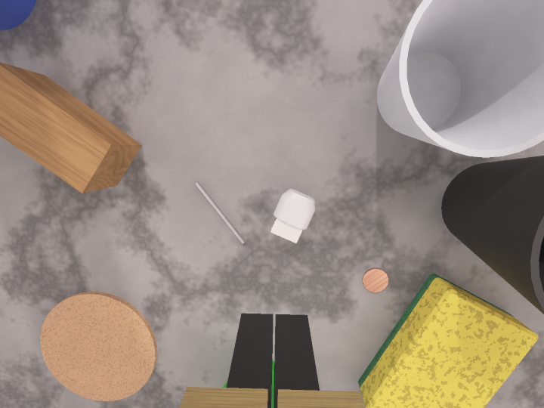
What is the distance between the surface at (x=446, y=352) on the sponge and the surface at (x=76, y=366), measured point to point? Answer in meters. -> 0.275
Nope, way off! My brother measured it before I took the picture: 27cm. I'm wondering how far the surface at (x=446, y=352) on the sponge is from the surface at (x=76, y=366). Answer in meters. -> 0.27
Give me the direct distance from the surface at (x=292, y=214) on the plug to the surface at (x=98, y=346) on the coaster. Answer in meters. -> 0.184
